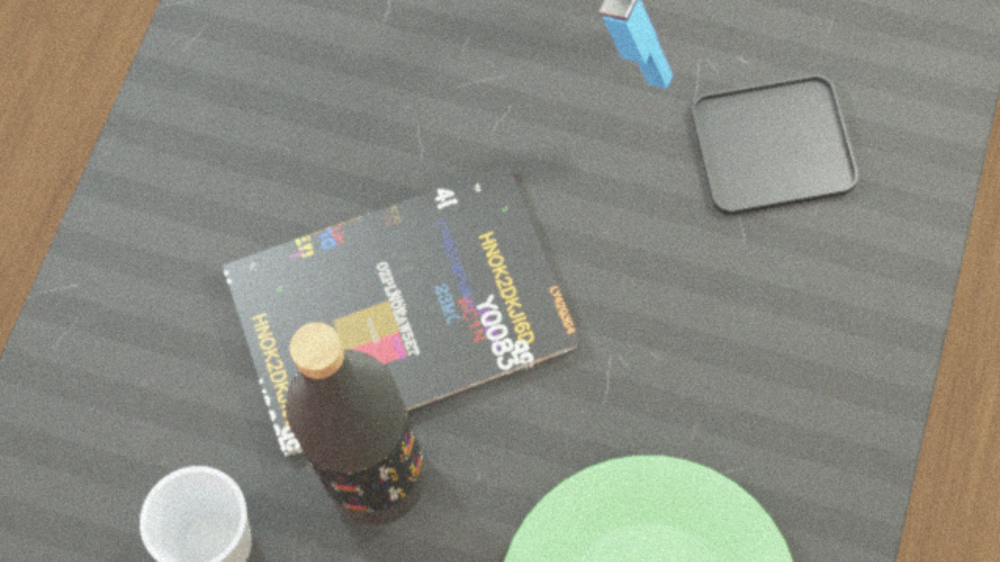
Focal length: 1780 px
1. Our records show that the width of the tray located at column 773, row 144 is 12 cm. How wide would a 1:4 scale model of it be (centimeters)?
3
